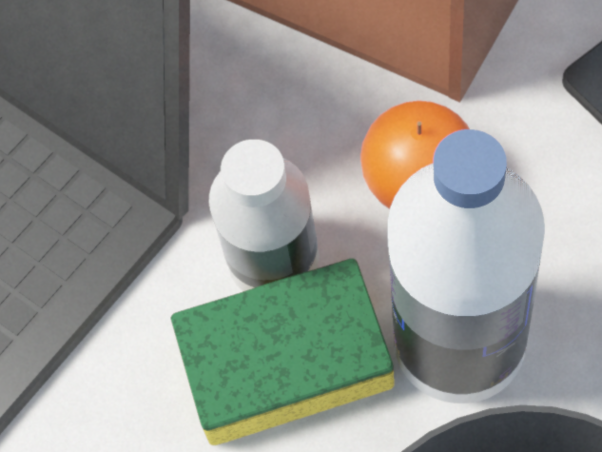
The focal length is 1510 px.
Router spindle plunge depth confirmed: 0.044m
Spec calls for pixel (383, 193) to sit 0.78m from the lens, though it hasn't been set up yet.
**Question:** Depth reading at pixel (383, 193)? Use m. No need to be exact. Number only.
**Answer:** 0.79

